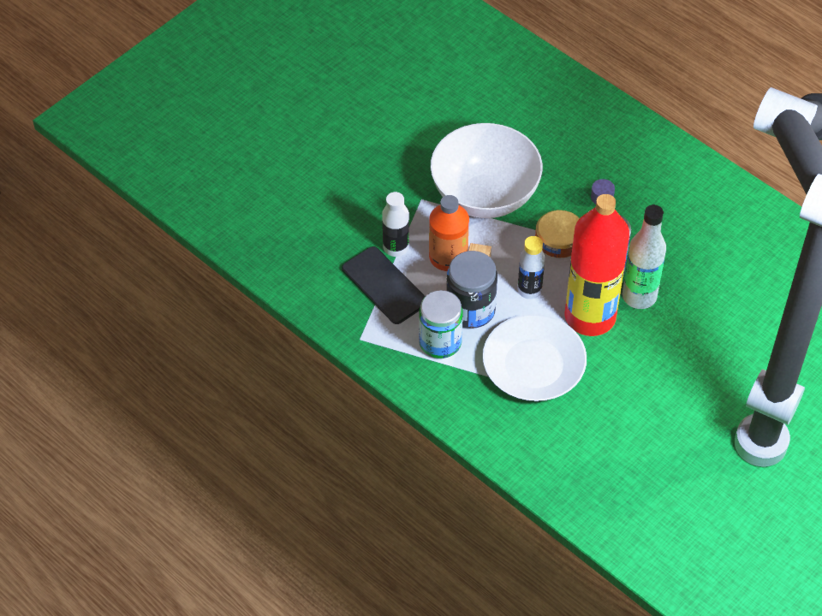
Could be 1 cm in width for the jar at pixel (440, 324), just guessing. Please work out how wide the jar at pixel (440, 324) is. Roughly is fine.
7 cm
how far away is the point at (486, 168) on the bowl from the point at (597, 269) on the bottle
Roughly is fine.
43 cm
